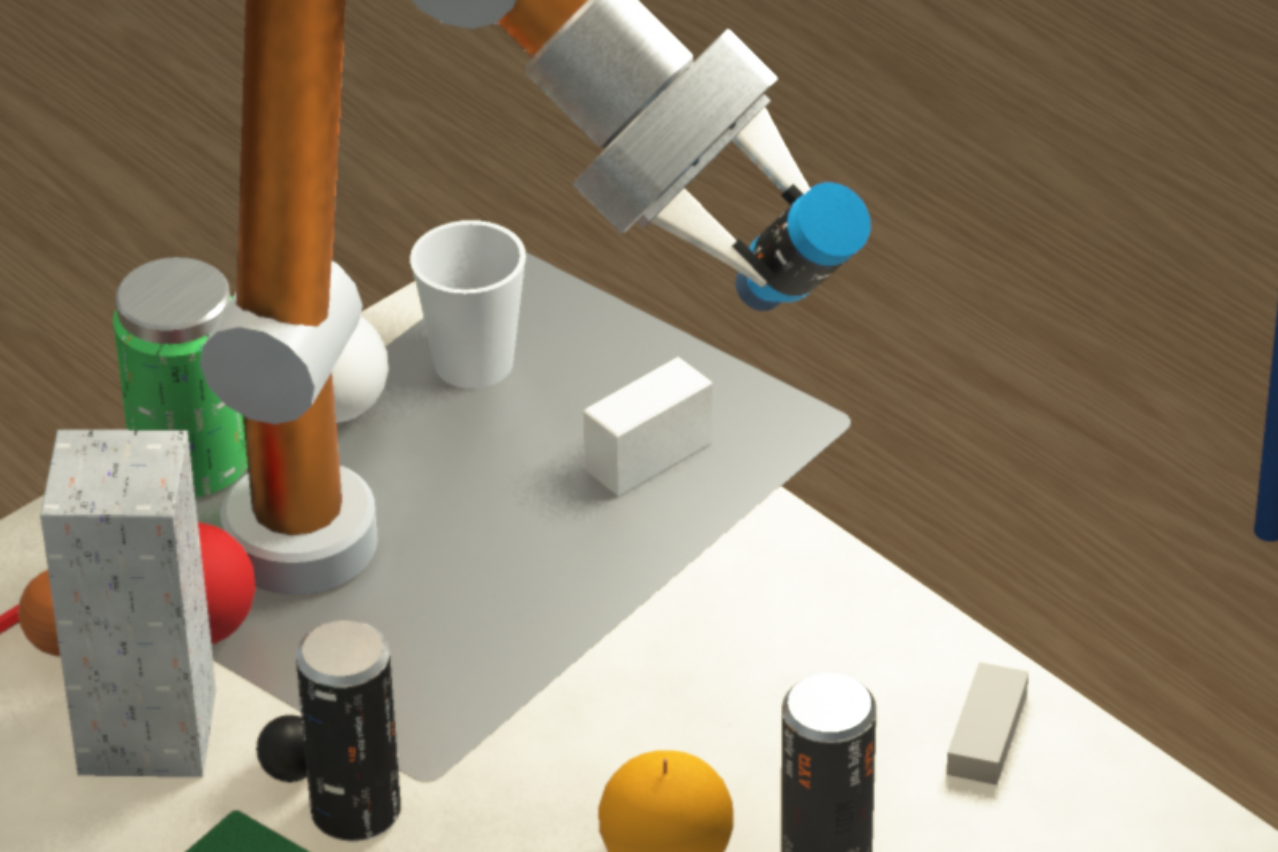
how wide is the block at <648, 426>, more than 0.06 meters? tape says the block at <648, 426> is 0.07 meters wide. Yes
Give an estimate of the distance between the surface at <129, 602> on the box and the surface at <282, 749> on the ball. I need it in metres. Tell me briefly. Straight line: 0.16 meters.
